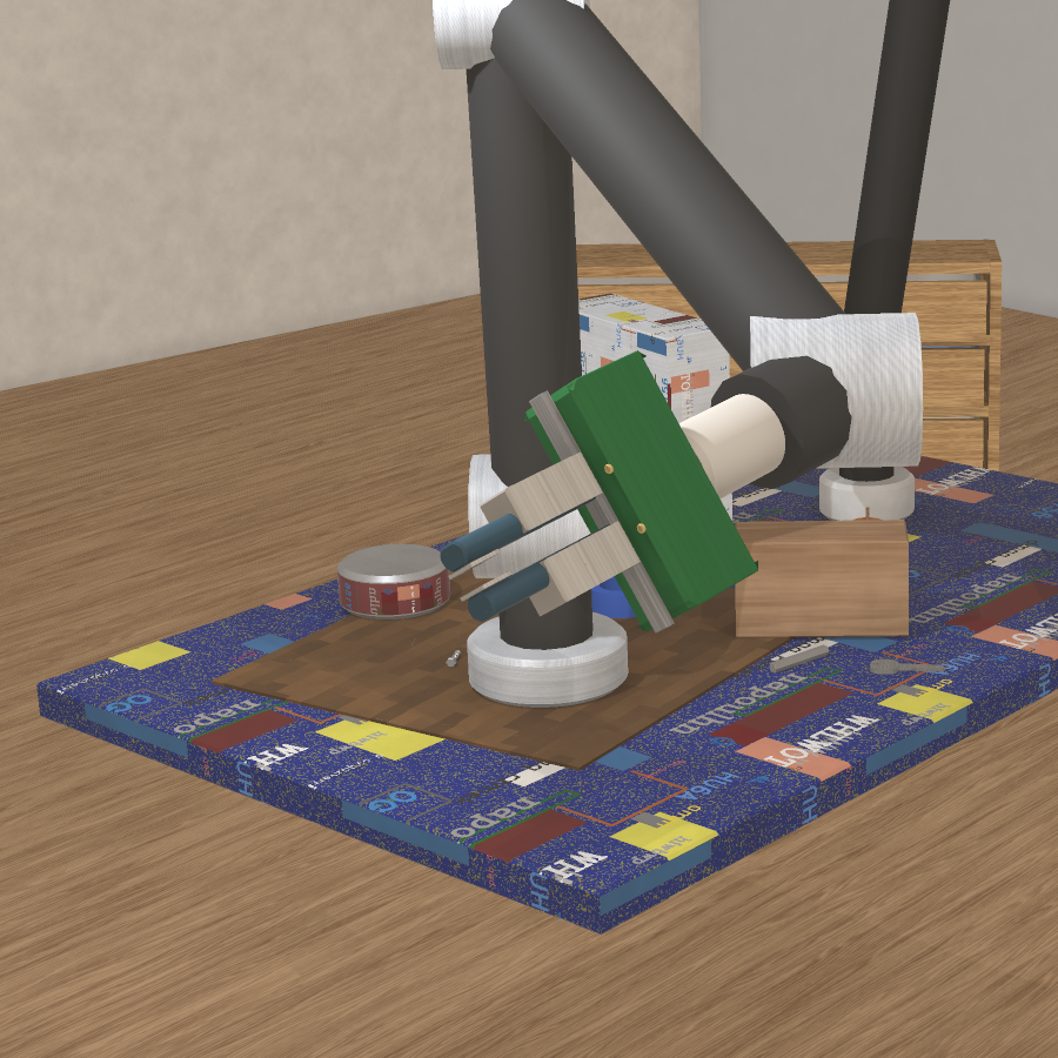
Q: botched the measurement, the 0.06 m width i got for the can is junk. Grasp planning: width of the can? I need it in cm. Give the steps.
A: Distance ≈ 188.3 cm
Edges: (339, 581), (449, 581)
Apparent span = 449 - 339 = 110 px
Focal length ≈ 2480 px
True span = distance * apparent span / focal length = 188.3 * 110 / 2480 = 8.4 cm
